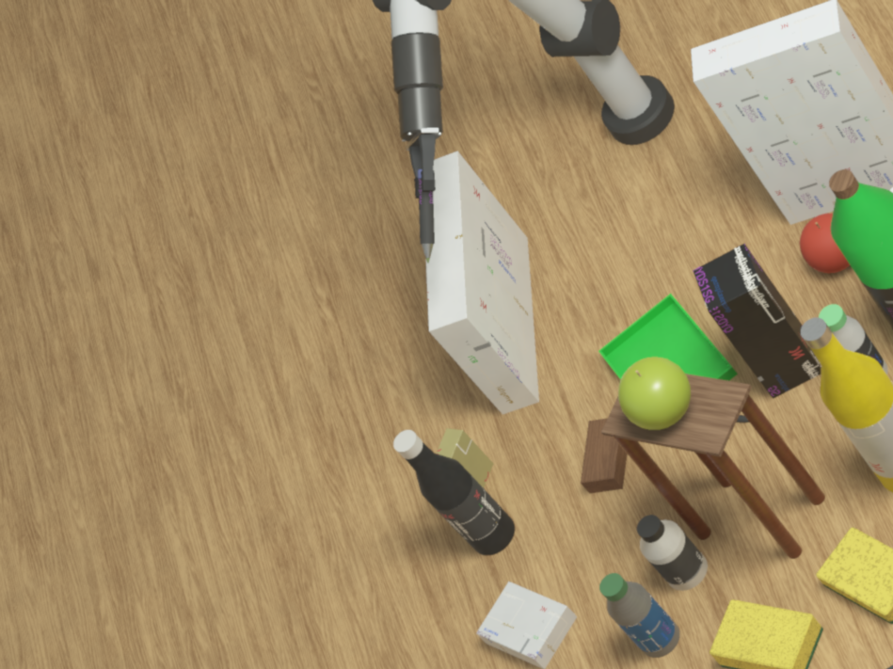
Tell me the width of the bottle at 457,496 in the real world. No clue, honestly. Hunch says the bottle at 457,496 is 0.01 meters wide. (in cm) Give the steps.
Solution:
Distance ≈ 348.5 cm
Edges: (435, 507), (470, 473)
Apparent size = sqrt((470 - 435)^2 + (507 - 473)^2) = 49 px
Focal length ≈ 2900 px
Actual size = distance * apparent size / focal length = 348.5 * 49 / 2900 = 5.9 cm
